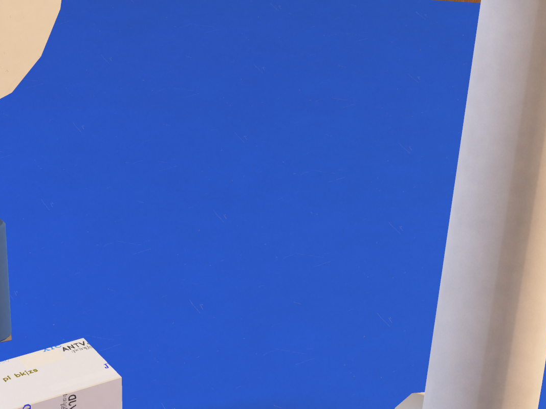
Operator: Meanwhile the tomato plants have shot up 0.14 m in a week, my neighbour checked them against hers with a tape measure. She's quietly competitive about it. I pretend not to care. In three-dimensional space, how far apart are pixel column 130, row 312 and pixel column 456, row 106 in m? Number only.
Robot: 0.53
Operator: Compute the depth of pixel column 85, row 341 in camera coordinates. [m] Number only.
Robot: 1.79
